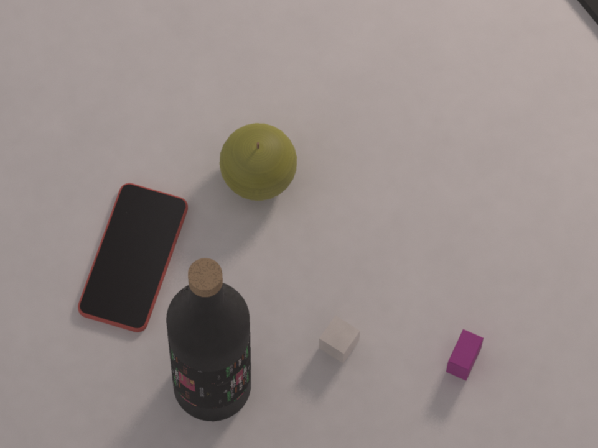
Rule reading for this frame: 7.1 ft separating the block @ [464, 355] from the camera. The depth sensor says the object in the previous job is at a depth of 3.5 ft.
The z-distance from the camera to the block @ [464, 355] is 7.1 ft.
